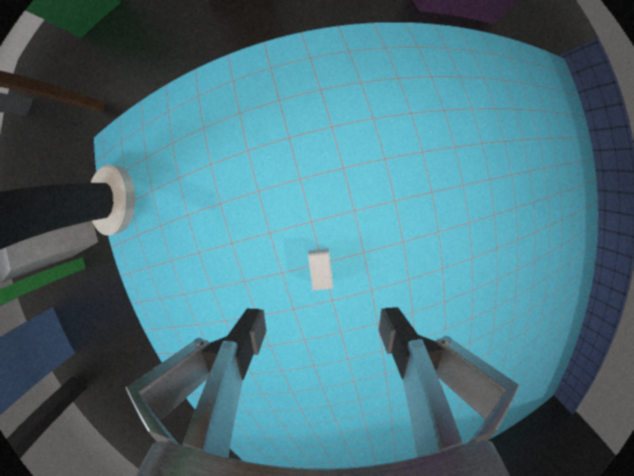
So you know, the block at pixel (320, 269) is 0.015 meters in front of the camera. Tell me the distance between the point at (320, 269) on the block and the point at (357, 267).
0.042 meters.

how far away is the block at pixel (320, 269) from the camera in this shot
0.015 meters can't be right. It looks like about 0.209 meters.

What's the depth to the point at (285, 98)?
0.199 meters.

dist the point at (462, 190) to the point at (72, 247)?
1.534 meters.

